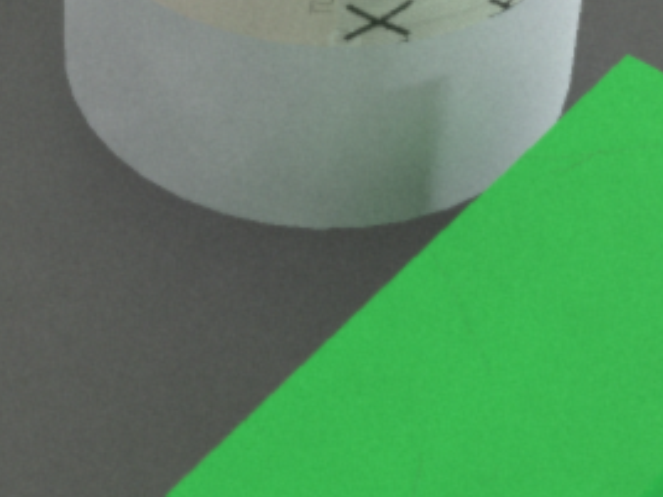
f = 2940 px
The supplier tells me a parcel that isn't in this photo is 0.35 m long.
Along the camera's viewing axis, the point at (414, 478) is 0.403 m out.
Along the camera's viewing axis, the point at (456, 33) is 0.457 m out.
